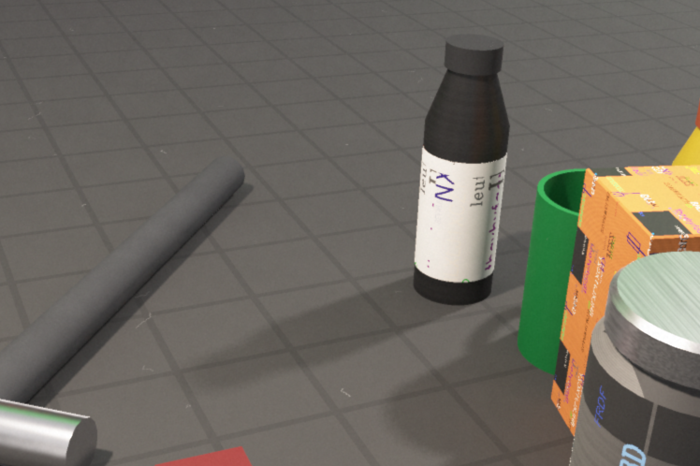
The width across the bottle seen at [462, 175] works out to 4 cm.
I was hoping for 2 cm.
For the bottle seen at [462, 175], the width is 4 cm.
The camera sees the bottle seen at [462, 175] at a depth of 56 cm.
